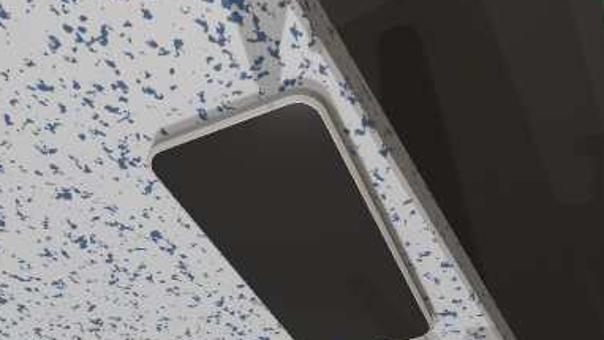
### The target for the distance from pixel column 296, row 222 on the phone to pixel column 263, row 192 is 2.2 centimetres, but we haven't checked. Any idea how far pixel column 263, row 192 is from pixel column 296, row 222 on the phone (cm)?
Somewhere around 1.9 centimetres.

